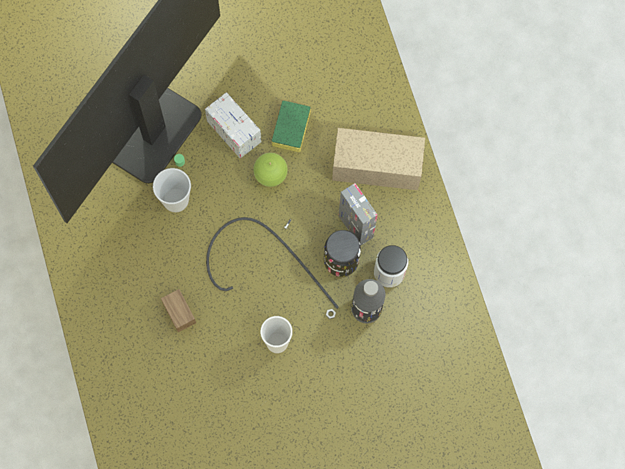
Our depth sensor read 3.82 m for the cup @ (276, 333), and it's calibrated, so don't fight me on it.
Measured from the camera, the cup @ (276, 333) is 3.82 m away.
